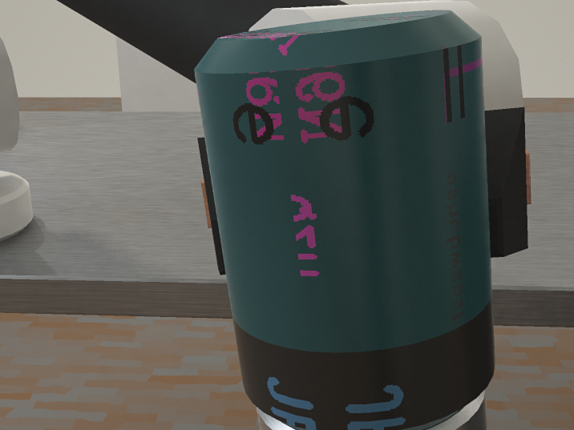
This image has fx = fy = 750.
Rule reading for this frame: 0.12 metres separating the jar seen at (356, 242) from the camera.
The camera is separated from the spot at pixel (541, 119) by 0.81 metres.
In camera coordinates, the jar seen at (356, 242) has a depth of 0.12 metres.
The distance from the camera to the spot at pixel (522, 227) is 0.17 metres.
